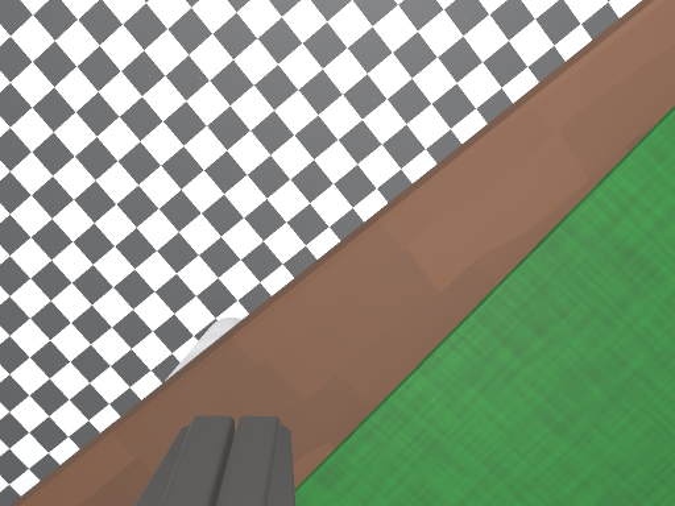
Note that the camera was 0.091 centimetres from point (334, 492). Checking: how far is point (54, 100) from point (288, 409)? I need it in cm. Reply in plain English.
About 82.4 centimetres apart.
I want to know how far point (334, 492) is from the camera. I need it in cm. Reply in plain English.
About 18.9 centimetres, going by the photo. Is 0.091 centimetres a typo?
